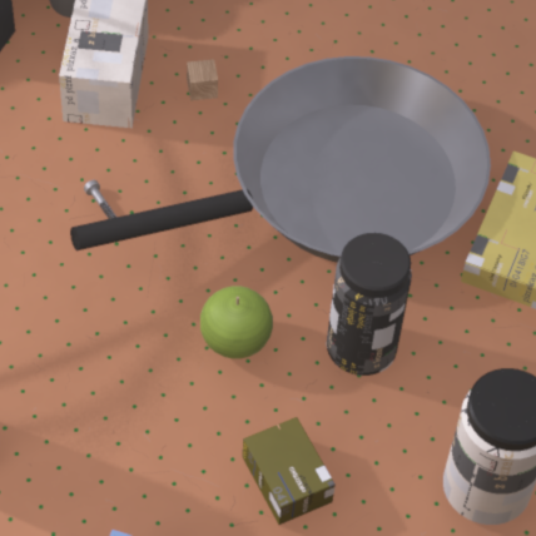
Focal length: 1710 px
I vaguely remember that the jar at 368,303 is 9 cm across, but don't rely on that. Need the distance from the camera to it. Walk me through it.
True size: about 6.2 cm
Edge pixels: (333, 297), (405, 311)
Size in the image = sqrt((405 - 333)^2 + (311 - 297)^2) = 73 px
Depth = focal length * true size / size in the image = 1710 * 6.2 / 73 = 145.2 cm
